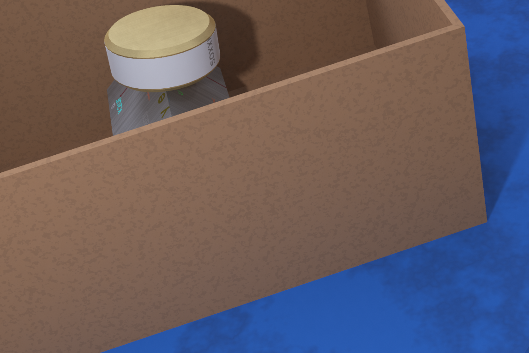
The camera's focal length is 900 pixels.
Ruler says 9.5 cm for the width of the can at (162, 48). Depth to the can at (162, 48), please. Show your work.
Physical size: about 9.5 cm (as stated)
Opposite edges: (108, 59), (217, 37)
Apparent size = sqrt((217 - 108)^2 + (59 - 37)^2) = 111 px
Depth = focal length * physical size / apparent size = 900 * 9.5 / 111 = 77.0 cm
